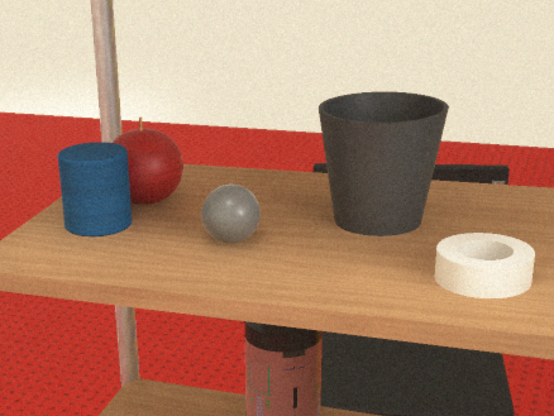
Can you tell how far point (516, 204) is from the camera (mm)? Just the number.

726

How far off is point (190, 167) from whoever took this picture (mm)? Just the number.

822

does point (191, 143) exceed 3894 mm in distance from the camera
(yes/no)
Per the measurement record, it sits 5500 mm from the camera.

Yes

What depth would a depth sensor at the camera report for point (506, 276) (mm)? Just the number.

576

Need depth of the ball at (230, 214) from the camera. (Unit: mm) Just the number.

640

